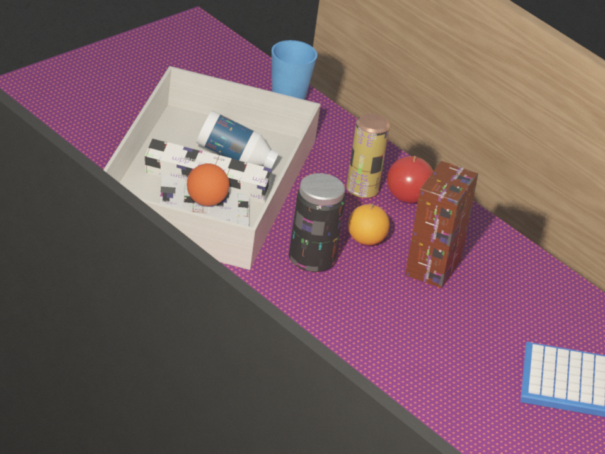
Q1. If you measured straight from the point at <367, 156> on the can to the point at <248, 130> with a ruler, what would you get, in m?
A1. 0.2 meters.

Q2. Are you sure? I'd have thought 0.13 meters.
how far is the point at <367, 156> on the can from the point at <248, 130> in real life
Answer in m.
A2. 0.2 meters.

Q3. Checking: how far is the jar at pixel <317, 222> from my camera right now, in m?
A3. 3.56 meters.

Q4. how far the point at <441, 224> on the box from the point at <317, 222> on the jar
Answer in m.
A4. 0.19 meters.

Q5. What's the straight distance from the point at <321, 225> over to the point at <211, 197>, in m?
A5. 0.21 meters.

